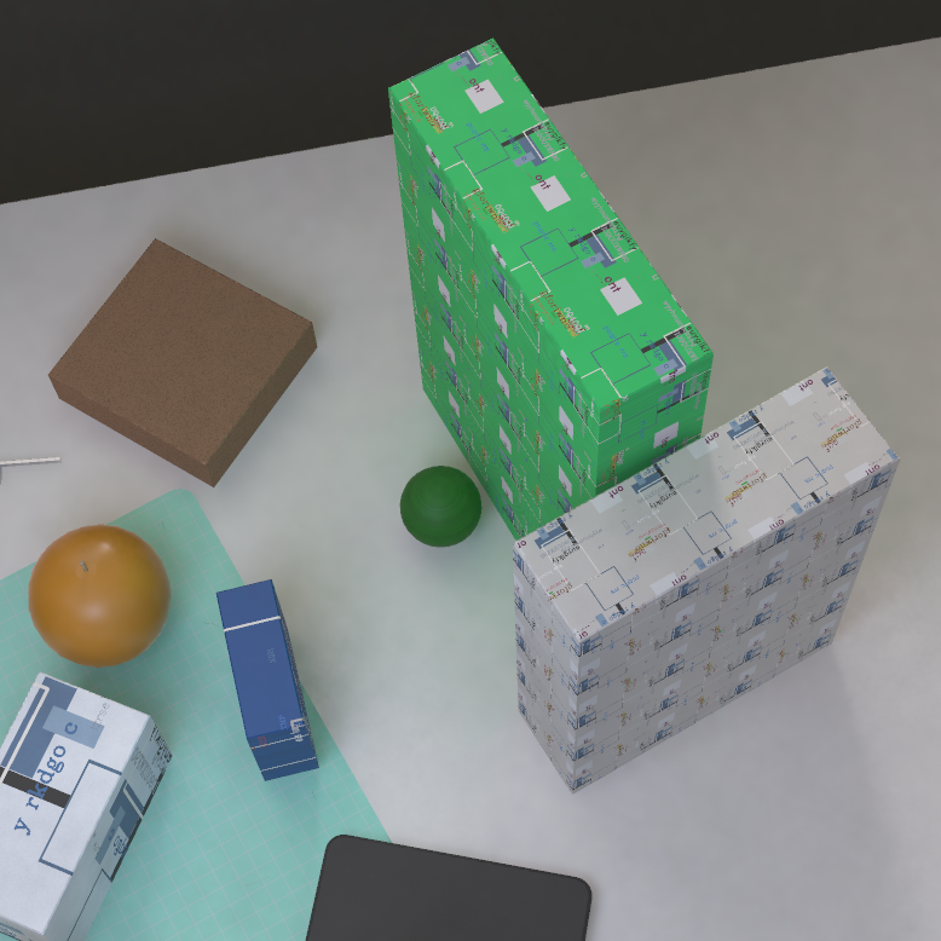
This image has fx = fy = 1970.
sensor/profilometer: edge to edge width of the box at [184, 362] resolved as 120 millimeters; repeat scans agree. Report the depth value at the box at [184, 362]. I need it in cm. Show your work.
Physical span ≈ 12.0 cm (as stated)
Opposite edges: (99, 310), (271, 409)
Apparent span = √((271 − 99)² + (409 − 310)²) = 198 px
Depth = focal length × physical span / apparent span = 1970 × 12.0 / 198 = 119.4 cm
